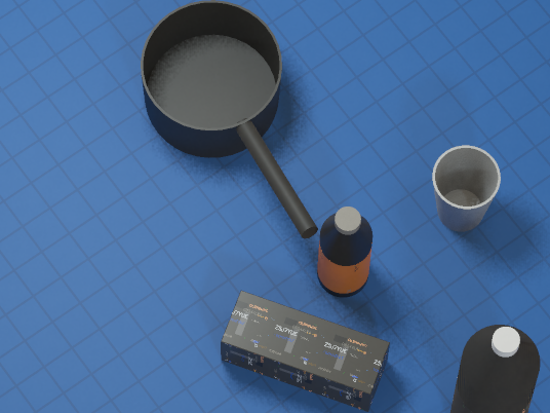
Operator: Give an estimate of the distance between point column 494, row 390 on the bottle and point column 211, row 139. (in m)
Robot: about 0.52 meters
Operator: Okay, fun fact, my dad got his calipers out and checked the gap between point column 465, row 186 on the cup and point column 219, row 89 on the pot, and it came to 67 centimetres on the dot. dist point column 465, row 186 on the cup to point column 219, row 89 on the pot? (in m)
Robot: 0.67 meters
